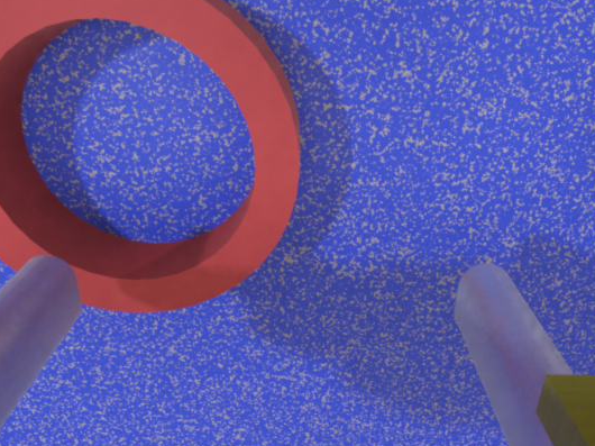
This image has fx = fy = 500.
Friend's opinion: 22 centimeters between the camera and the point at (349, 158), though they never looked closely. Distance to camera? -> Approx. 16.5 centimeters.
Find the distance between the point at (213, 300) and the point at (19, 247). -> Approx. 6.7 centimeters.
